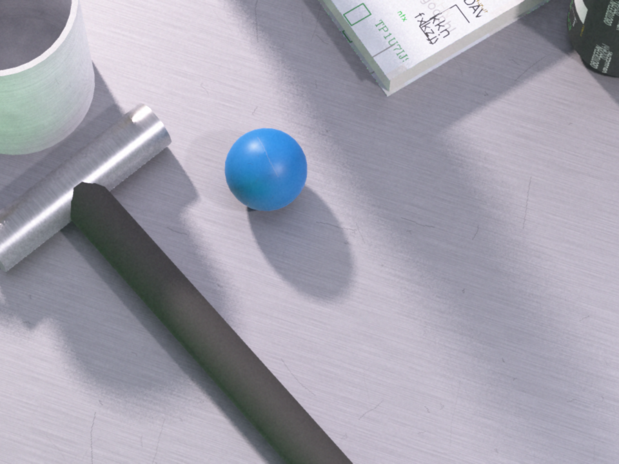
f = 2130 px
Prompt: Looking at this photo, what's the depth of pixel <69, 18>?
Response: 104.2cm.

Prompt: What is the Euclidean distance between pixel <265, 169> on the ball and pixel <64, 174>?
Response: 10.5cm.

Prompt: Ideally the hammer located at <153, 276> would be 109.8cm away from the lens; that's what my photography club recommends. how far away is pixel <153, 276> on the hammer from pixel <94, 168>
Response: 6.6cm.

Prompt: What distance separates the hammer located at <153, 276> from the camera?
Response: 107.3cm.

